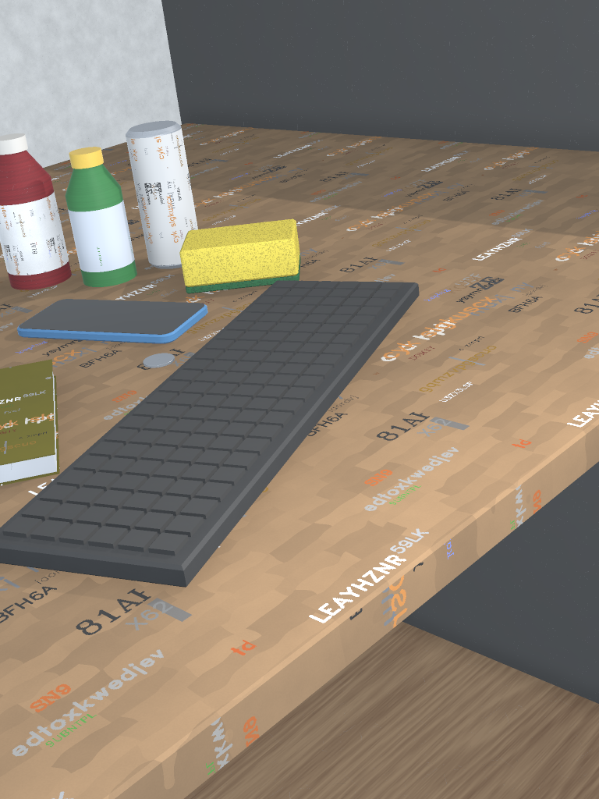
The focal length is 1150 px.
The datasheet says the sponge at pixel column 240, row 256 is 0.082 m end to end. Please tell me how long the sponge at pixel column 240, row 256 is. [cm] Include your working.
True size = 8.2 cm (from the question)
No estimate is needed, so the answer is 8.2 cm.
